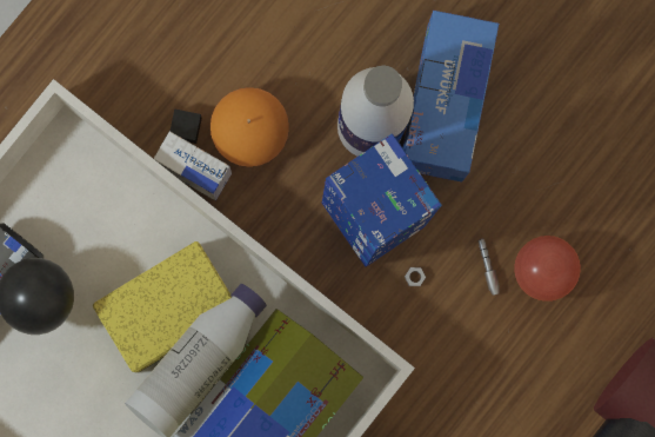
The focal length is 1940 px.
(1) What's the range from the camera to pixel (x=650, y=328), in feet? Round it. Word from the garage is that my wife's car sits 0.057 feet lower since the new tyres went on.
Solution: Approximately 6 feet
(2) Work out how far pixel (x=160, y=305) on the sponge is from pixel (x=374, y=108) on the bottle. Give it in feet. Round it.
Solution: Approximately 1 foot
